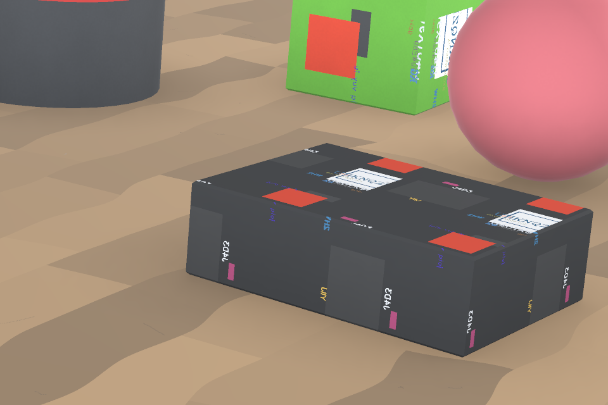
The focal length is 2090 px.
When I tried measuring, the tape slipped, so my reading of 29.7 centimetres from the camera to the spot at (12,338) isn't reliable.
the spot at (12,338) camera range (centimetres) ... 53.7
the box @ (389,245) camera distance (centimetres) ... 55.6
